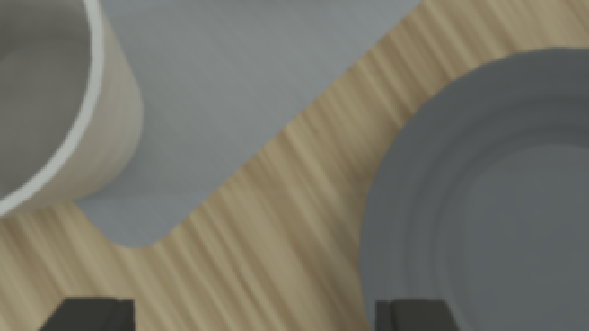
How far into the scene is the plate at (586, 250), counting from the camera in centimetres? 31.1 centimetres.
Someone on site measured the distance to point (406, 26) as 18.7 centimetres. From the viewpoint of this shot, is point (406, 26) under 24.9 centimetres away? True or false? True.
